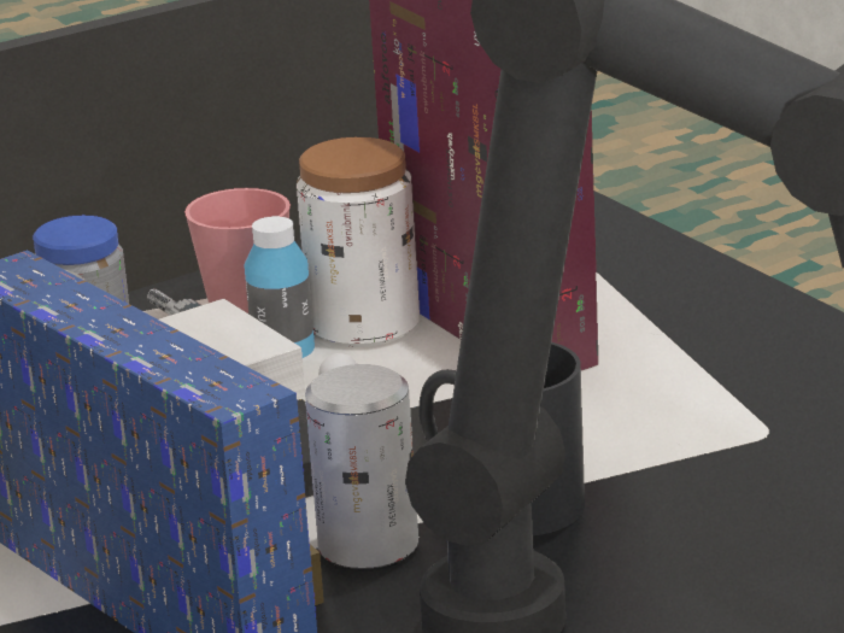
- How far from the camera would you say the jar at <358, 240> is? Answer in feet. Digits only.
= 6.4
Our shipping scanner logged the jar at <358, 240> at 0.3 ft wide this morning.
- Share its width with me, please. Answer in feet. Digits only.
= 0.3
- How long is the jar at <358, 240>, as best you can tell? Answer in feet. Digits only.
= 0.6
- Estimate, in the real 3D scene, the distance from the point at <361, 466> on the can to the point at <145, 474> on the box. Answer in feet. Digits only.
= 0.6
